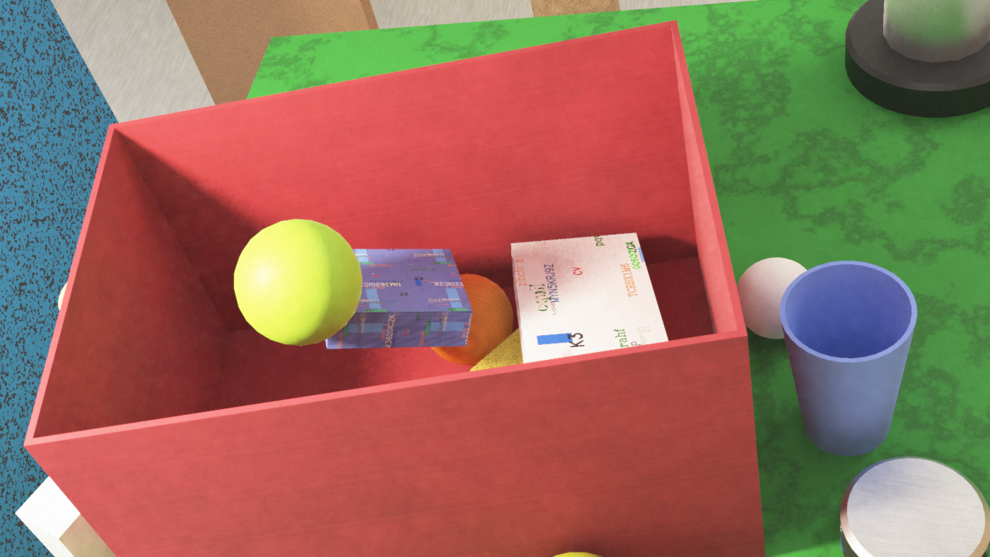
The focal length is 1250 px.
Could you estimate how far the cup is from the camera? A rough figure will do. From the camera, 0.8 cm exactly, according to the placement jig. It looks closer to 0.8 metres, so I'd double-check that 0.8 cm.
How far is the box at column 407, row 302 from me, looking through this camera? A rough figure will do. Approximately 0.81 metres
